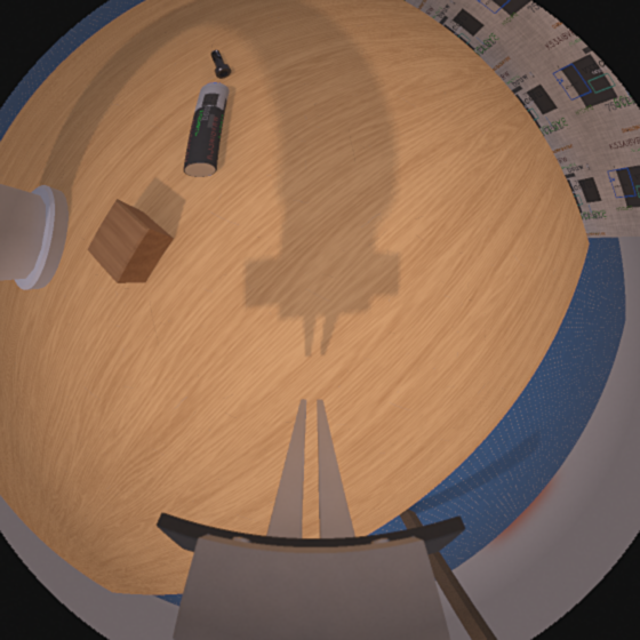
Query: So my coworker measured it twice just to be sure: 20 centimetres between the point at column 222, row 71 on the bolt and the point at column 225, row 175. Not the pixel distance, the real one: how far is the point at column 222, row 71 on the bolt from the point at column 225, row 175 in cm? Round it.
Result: 20
